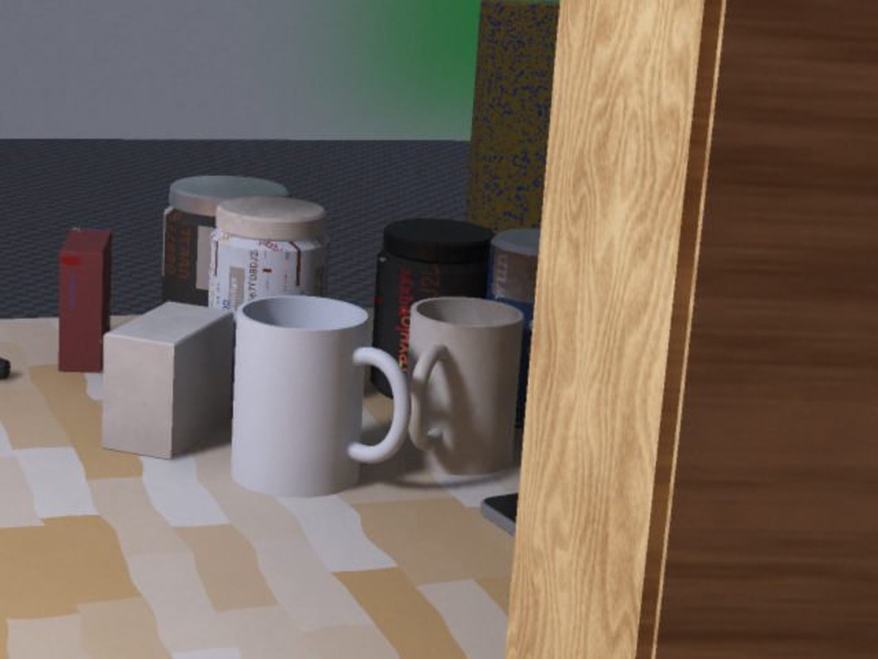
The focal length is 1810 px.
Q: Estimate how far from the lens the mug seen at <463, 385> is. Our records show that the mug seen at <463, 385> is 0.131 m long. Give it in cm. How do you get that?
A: Real size = 13.1 cm (given)
Opposite edges: (454, 474), (468, 298)
Size in pixels = sqrt((468 - 454)**2 + (474 - 298)**2) = 177 px
Depth = focal length * real size / size in pixels = 1810 * 13.1 / 177 = 134.0 cm
